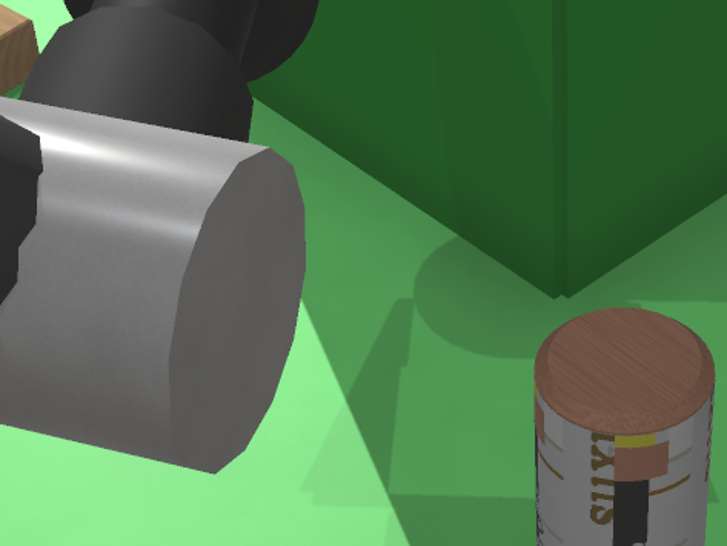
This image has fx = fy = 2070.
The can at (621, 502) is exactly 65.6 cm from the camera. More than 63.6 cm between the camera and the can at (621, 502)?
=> yes
